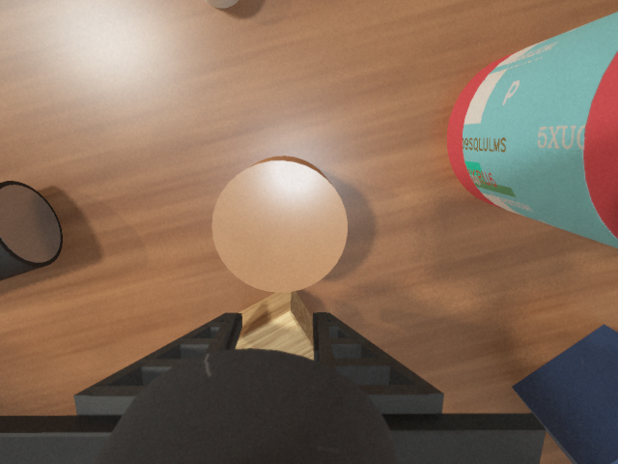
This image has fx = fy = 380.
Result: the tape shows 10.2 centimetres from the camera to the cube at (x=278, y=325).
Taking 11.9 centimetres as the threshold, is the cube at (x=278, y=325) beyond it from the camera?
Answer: nope
